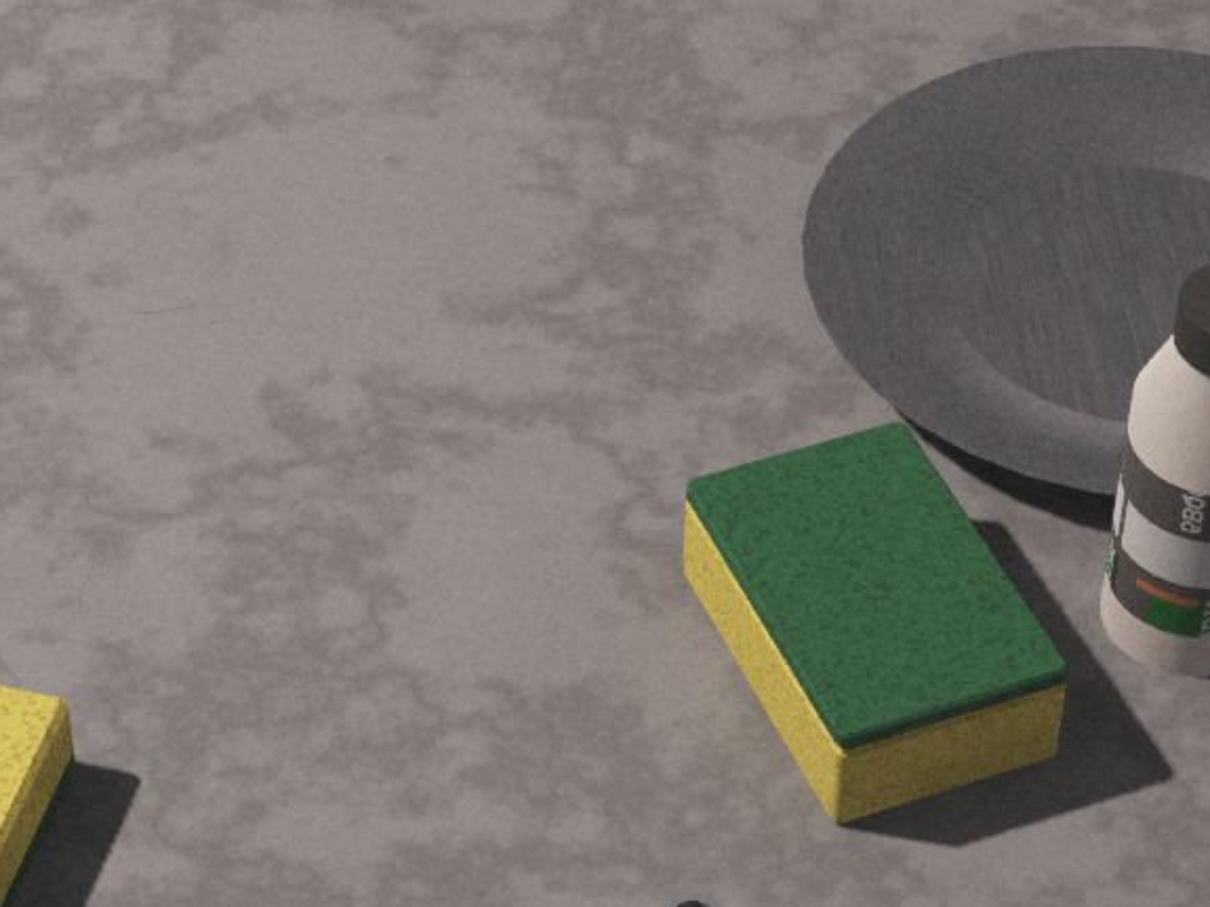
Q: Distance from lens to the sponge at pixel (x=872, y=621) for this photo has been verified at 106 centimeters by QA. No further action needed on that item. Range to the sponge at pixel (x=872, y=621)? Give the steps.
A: Distance from the camera ≈ 106.0 cm (from the question)
No estimate is needed, so the answer is 106.0 cm.
